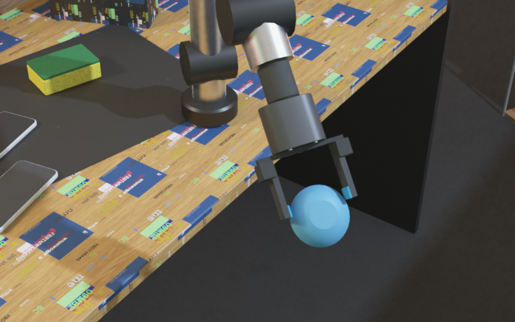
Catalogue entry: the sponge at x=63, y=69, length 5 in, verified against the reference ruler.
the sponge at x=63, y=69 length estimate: 5 in.
